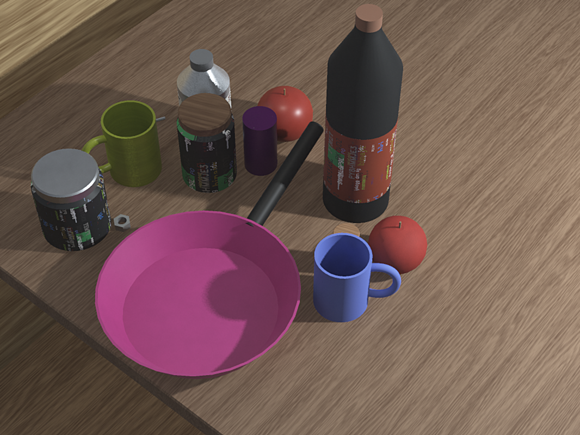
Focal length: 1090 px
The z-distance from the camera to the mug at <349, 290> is 1.26 m.
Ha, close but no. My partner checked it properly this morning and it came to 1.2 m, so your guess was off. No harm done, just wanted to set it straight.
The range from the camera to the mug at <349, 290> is 1.2 m.
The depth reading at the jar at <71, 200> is 1.23 m.
